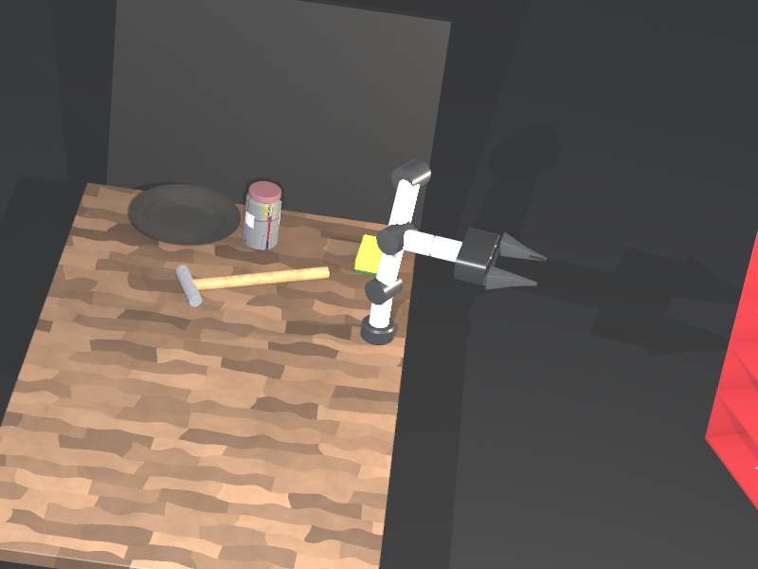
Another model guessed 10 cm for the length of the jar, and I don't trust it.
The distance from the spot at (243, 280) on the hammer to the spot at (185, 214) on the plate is 28 cm.
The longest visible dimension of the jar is 15 cm.
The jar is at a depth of 460 cm.
